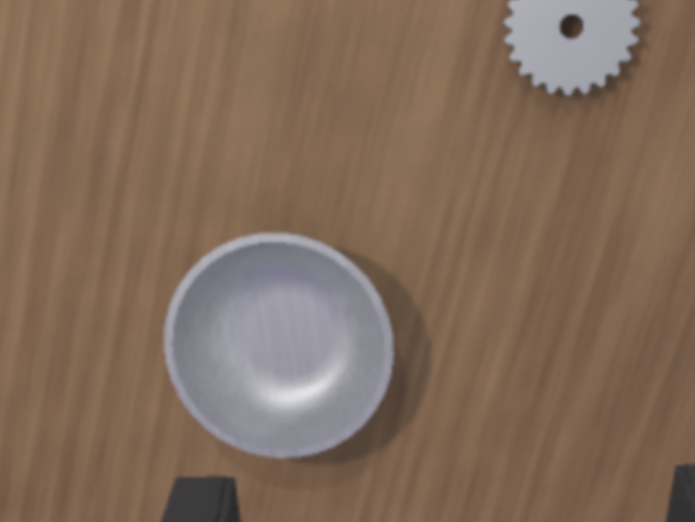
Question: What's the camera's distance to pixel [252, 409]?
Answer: 37.8 centimeters, roughly.

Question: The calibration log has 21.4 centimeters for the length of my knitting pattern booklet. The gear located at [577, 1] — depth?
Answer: I'd estimate 34.3 centimeters.

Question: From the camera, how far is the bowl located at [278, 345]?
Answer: The bowl located at [278, 345] sits about 38 centimeters away.

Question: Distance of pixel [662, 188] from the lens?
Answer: Looks like 35.8 centimeters.

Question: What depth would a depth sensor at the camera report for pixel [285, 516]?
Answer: Around 39.6 centimeters.

